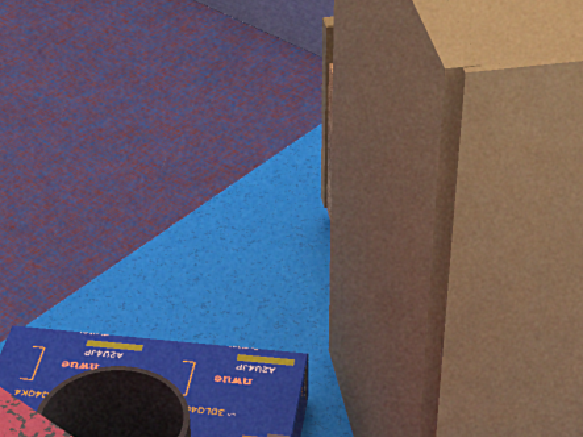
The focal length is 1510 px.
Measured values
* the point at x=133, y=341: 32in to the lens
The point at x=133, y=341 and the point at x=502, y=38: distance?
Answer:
Roughly 13.6in
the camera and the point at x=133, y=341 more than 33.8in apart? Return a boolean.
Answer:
False
